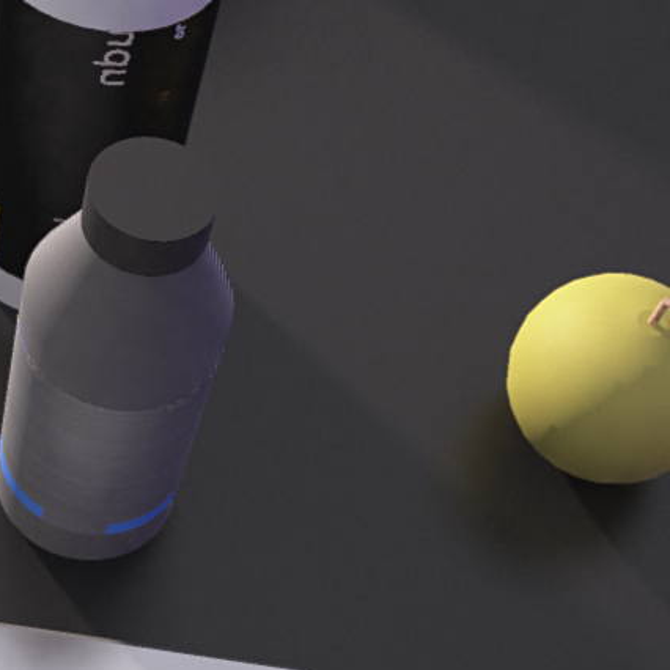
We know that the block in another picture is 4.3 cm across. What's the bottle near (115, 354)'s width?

5 cm.

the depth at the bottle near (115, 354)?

39.6 cm.

